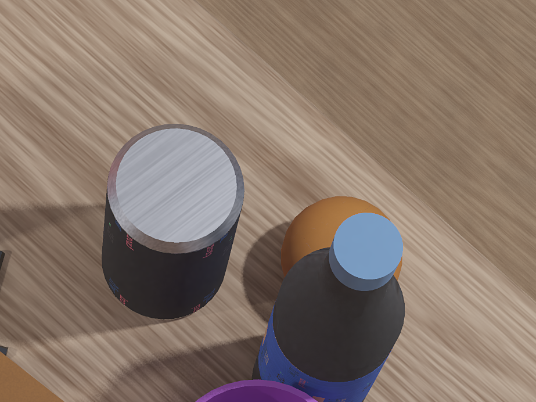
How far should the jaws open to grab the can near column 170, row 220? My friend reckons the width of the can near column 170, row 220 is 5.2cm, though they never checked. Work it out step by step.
Distance ≈ 108.5 cm
Opposite edges: (104, 215), (236, 228)
Span in pixels = √((236 − 104)² + (228 − 215)²) = 133 px
Focal length ≈ 2250 px
True span = distance × span in pixels ÷ focal length = 108.5 × 133 ÷ 2250 = 6.4 cm
